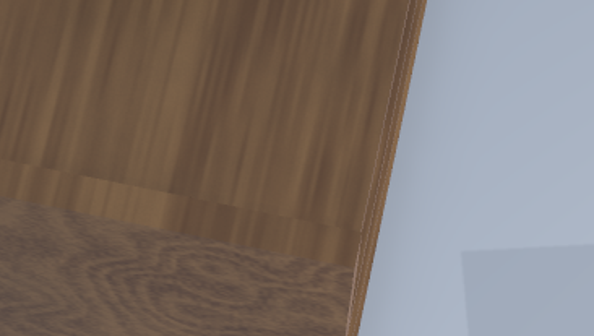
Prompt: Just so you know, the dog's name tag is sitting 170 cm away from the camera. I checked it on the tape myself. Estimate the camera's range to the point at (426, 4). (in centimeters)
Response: 142.6 cm.

